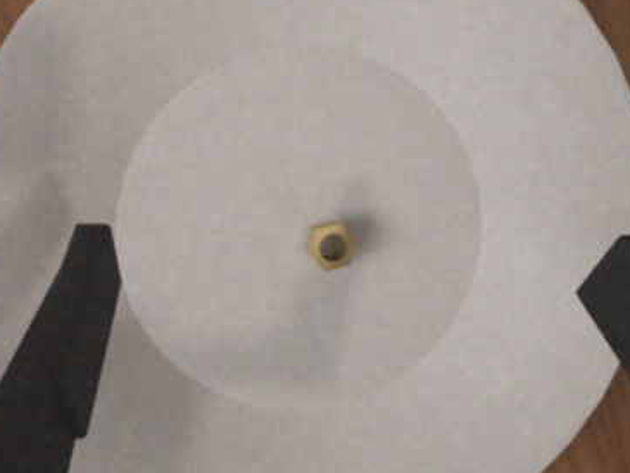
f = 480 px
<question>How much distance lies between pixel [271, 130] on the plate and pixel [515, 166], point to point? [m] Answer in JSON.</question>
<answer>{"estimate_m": 0.092}</answer>
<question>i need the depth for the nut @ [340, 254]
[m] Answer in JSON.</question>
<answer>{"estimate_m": 0.187}</answer>
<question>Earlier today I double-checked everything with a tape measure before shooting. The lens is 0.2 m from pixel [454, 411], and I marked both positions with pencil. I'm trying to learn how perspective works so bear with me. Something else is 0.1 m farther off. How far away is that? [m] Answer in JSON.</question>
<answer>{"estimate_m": 0.3}</answer>
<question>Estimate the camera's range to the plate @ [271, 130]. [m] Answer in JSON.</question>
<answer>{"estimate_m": 0.168}</answer>
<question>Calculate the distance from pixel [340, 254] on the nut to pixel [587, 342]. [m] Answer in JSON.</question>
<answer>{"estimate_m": 0.091}</answer>
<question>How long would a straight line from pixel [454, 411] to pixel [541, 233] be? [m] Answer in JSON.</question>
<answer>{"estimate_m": 0.072}</answer>
